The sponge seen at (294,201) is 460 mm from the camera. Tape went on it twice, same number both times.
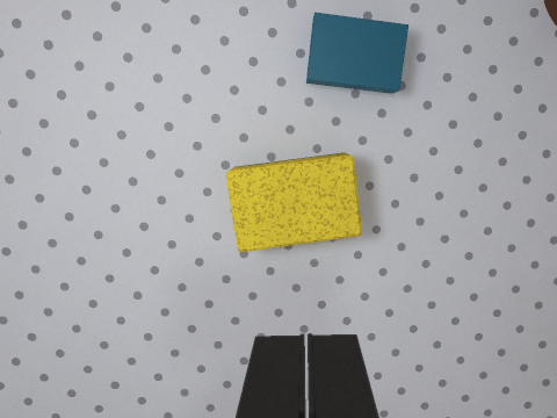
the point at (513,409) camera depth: 552 mm
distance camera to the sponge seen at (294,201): 460 mm
